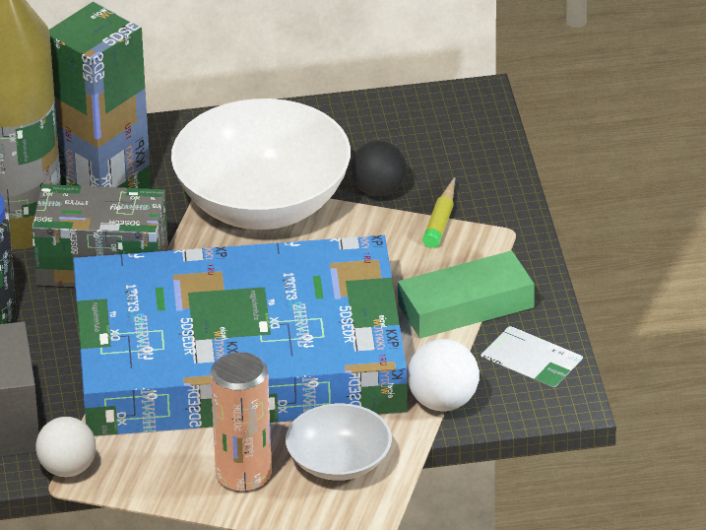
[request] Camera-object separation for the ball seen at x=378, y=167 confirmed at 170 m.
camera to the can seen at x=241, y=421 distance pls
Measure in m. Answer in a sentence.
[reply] Its depth is about 4.25 m.
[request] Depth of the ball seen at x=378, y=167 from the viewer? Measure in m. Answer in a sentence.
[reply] Roughly 4.61 m. The 170 m figure must have the wrong number or unit.
